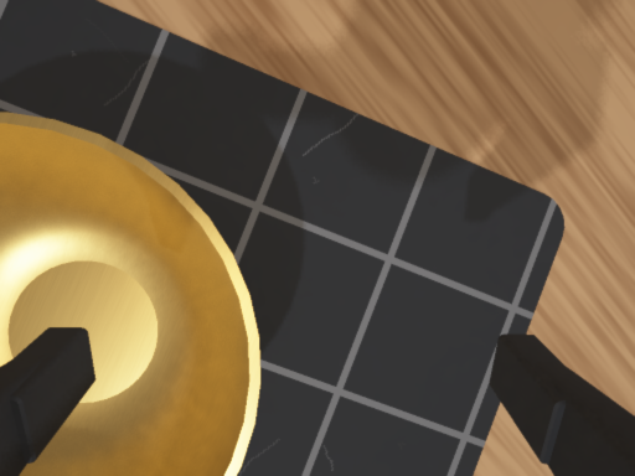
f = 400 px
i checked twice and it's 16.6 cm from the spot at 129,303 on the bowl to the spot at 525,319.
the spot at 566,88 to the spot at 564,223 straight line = 6 cm
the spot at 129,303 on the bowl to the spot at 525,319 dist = 16.6 cm
